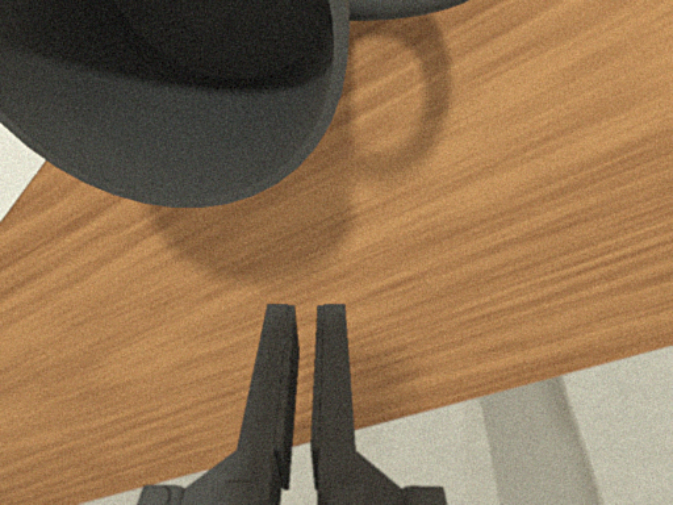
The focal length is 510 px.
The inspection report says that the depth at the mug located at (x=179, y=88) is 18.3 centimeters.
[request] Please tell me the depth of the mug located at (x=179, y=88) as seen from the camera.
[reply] 18.3 centimeters
